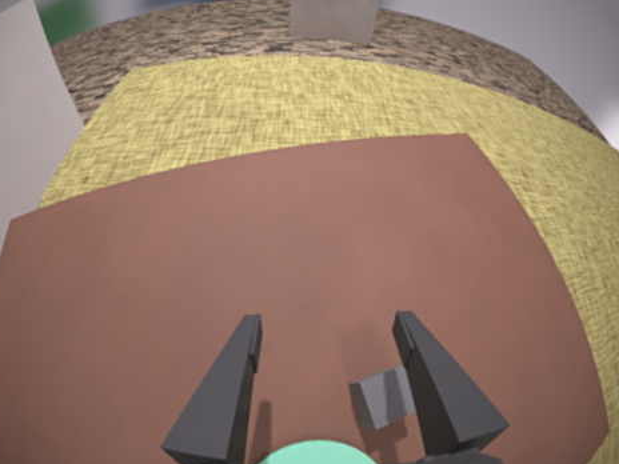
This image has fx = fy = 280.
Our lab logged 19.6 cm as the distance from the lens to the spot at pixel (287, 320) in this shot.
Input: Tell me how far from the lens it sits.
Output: 19.6 cm
